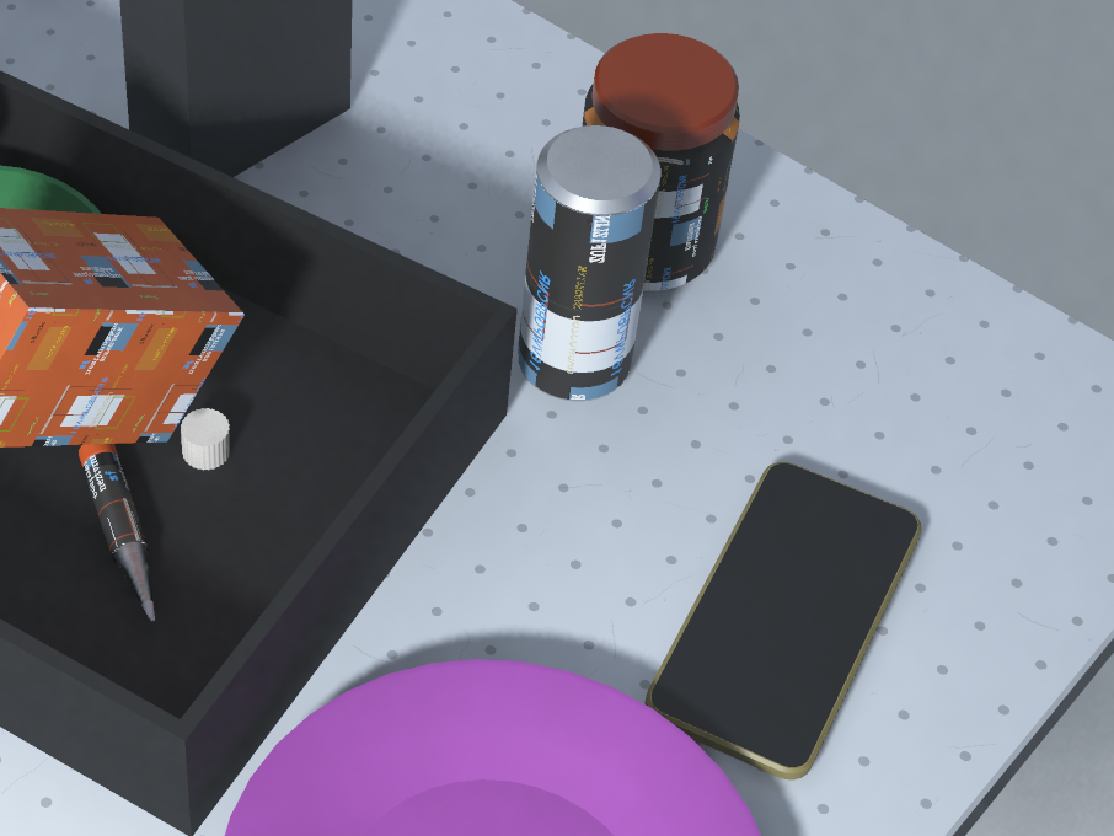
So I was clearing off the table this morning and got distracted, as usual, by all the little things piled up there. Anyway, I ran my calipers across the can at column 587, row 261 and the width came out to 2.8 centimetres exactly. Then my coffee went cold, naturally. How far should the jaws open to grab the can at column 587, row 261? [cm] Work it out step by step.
True size = 2.8 cm (as stated)
No estimate is needed, so the answer is 2.8 cm.
